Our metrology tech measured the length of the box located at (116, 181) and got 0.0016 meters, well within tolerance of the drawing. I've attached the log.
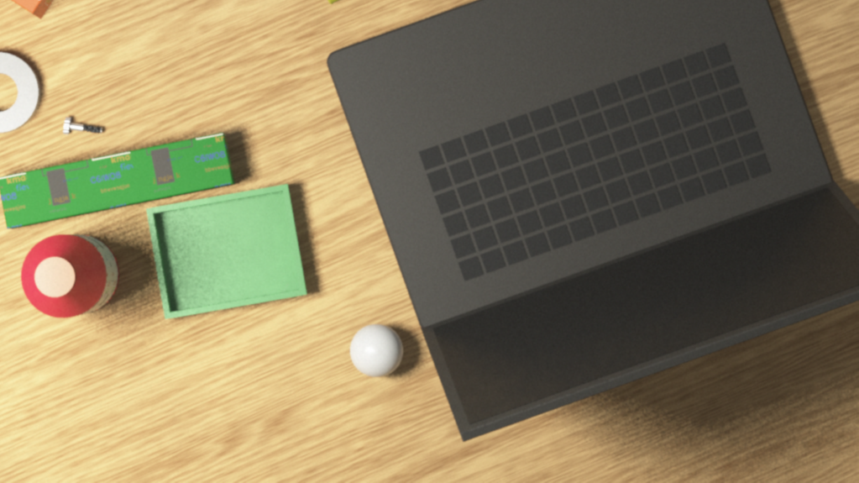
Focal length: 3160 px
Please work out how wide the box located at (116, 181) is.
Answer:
Around 0.04 meters, I'd say.
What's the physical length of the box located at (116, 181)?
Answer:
0.0016 meters can't be right. It looks like about 0.19 meters.
